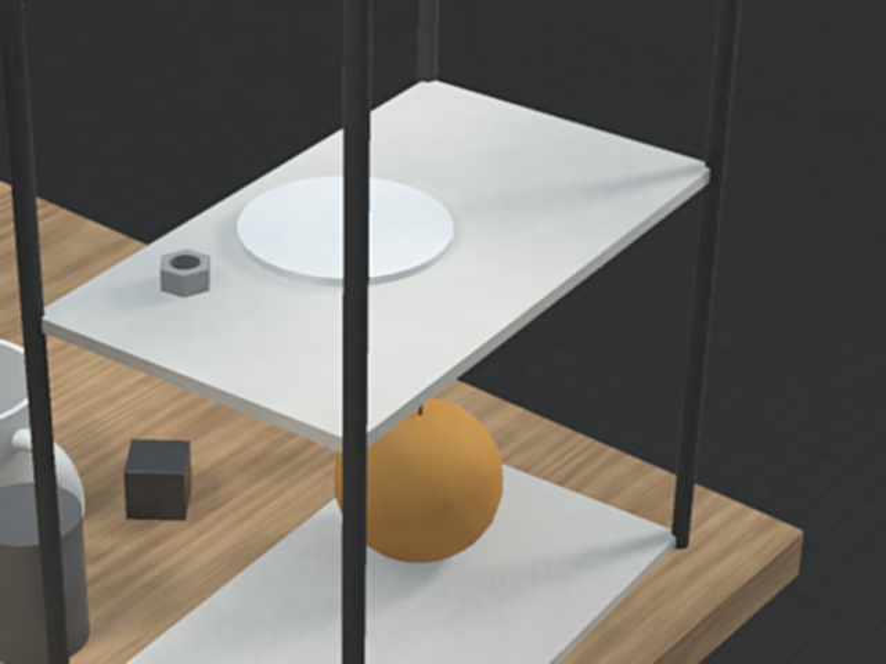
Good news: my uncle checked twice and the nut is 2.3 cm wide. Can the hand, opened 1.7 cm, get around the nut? no
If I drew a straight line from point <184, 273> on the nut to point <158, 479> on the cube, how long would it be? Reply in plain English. 28.6 cm
